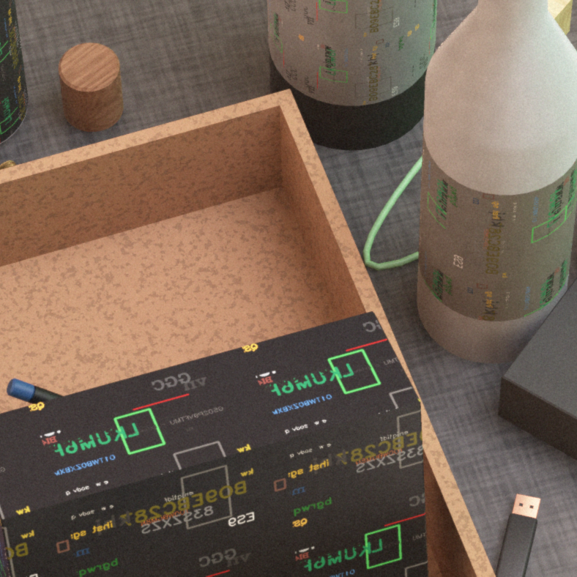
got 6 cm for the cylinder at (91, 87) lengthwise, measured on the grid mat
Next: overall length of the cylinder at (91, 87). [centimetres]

6 cm.

